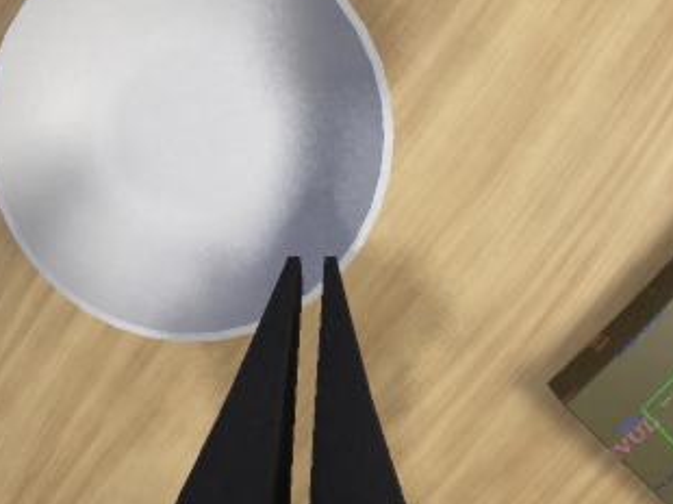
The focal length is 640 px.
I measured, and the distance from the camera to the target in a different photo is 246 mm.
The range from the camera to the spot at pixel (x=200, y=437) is 262 mm.
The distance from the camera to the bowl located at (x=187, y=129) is 225 mm.
